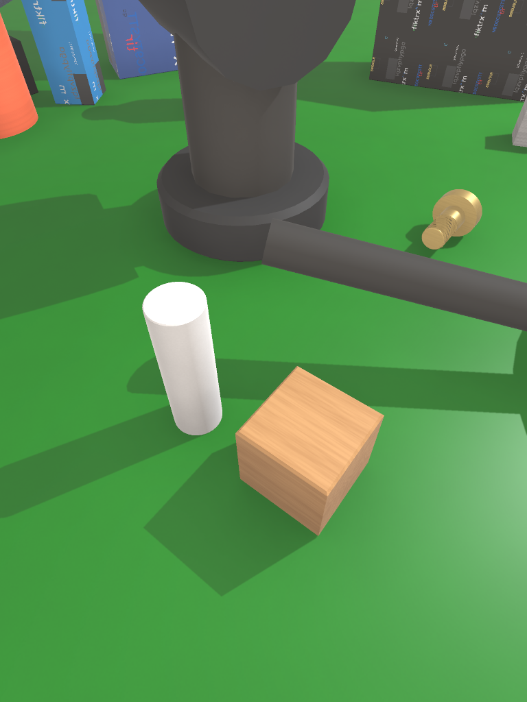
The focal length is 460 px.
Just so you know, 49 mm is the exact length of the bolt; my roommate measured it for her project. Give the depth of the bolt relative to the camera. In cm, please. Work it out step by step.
True size ≈ 4.9 cm (given)
Opposite edges: (425, 245), (474, 195)
Apparent size = sqrt((474 - 425)^2 + (245 - 195)^2) = 70 px
Distance from the camera = focal length * true size / apparent size = 460 * 4.9 / 70 = 32.2 cm
